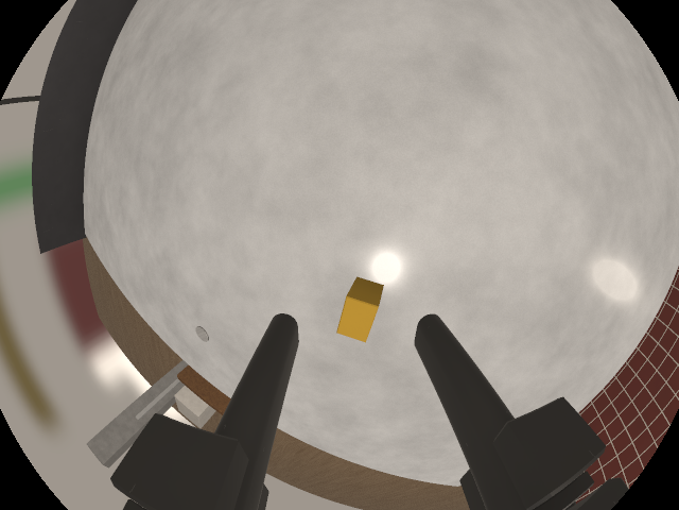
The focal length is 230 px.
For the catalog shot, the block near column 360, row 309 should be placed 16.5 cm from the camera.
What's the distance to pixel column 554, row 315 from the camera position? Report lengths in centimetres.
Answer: 11.7 cm
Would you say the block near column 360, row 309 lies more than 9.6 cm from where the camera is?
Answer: yes
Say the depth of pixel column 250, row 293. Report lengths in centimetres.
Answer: 18.2 cm
